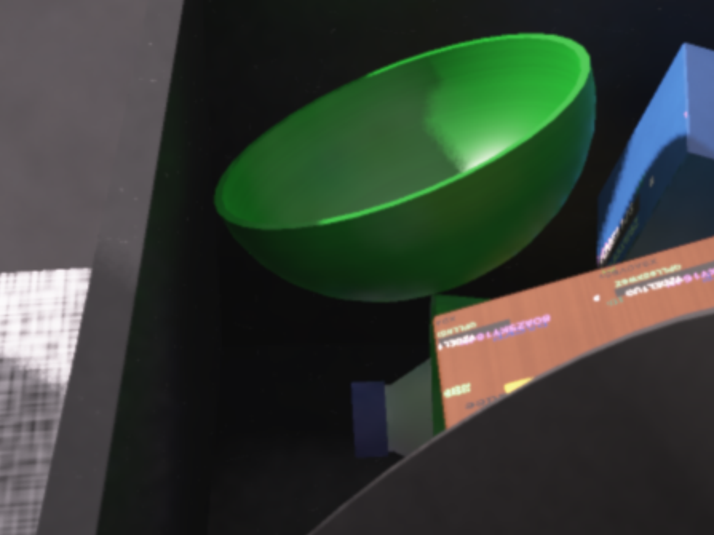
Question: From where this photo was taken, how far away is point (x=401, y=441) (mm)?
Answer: 564 mm

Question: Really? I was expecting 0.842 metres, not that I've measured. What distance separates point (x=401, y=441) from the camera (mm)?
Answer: 564 mm

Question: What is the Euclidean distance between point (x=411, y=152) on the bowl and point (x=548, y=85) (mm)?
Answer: 64 mm

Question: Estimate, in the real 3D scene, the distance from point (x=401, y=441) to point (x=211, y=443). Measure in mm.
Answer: 104 mm

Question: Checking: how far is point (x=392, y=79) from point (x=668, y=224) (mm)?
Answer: 121 mm

